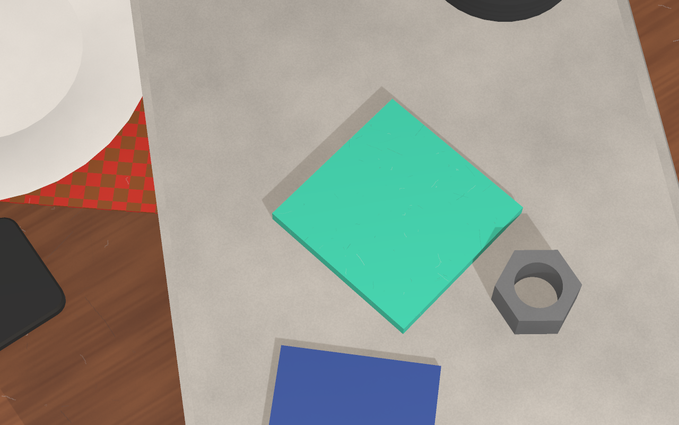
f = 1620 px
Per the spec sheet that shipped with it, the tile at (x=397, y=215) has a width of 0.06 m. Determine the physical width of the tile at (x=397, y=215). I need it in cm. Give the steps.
Real size ≈ 6.0 cm (from the question)
No estimate is needed, so the answer is 6.0 cm.
